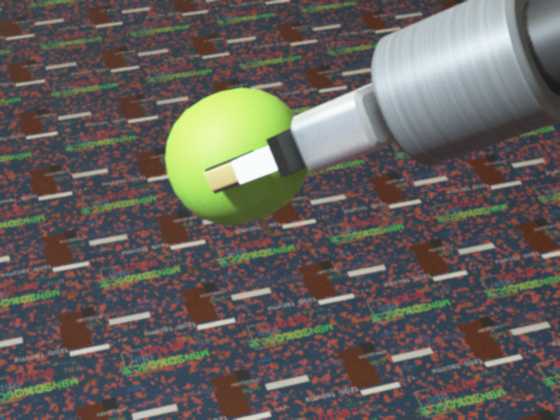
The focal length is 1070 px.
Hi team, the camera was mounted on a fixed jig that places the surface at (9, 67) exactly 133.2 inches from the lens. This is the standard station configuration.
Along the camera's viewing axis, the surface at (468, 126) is 24.3 inches out.
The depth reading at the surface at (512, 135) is 24.7 inches.
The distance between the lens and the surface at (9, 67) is 133.2 inches.
